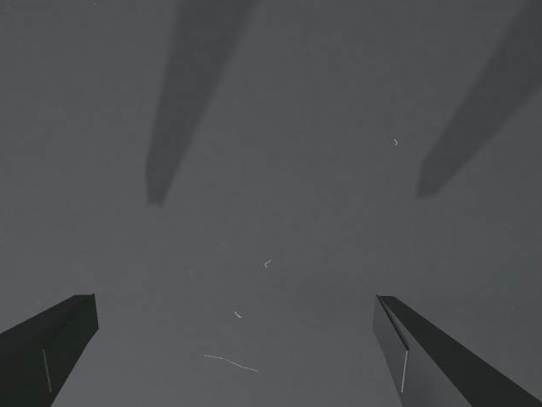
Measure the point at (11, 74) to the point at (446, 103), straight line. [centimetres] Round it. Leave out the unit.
15
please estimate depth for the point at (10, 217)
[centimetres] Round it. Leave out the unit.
14
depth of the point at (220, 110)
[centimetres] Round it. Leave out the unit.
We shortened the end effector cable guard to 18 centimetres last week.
13
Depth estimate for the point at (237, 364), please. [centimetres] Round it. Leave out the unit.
16
